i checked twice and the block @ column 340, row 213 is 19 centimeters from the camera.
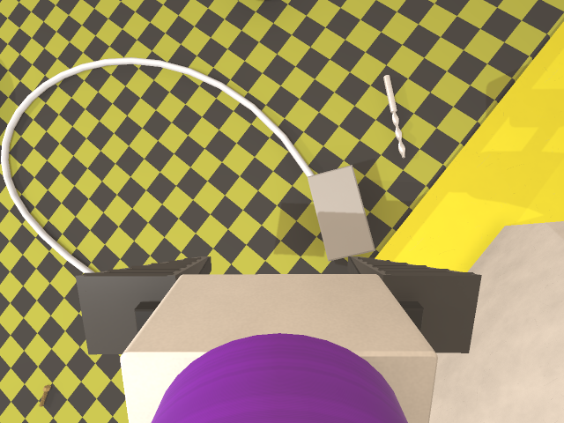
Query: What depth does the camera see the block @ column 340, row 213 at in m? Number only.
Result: 0.19
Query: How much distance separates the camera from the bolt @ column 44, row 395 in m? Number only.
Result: 0.259
